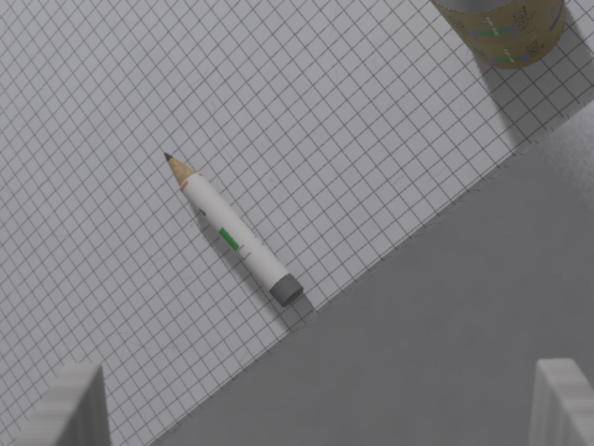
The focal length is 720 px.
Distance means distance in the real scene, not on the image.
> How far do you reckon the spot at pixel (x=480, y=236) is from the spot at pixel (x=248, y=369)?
652mm.
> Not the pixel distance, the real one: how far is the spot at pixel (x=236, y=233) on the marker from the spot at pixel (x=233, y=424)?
831mm.
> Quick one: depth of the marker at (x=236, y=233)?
432mm.
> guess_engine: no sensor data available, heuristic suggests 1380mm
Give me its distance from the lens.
432mm.
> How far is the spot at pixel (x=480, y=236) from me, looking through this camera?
1030mm.
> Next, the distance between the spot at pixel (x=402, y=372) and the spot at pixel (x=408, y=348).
38mm.
